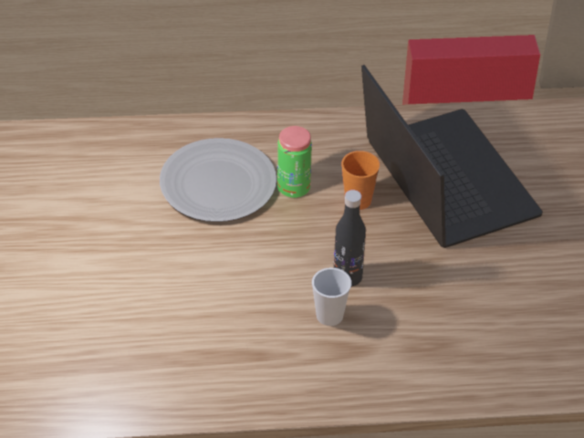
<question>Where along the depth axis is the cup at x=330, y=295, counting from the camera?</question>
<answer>roughly 2.95 meters</answer>
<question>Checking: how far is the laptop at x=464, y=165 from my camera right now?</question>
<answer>roughly 3.23 meters</answer>
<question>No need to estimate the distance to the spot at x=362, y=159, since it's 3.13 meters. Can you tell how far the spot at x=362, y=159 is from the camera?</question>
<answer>3.13 meters</answer>
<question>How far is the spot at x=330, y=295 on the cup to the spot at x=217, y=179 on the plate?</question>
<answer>roughly 0.42 meters</answer>
